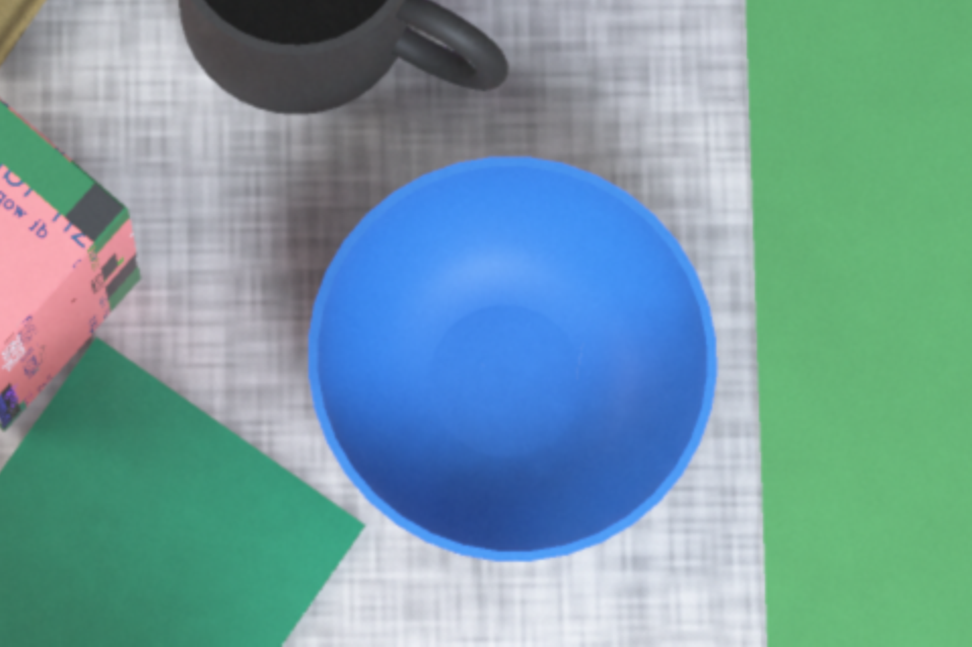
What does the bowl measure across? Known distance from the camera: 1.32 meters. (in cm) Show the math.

Depth ≈ 132.0 cm (as stated)
Edge pixels: (309, 358), (715, 358)
Span in the image = 715 − 309 = 406 px
Focal length ≈ 4860 px
Real span = depth × span in the image ÷ focal length = 132.0 × 406 ÷ 4860 = 11.0 cm
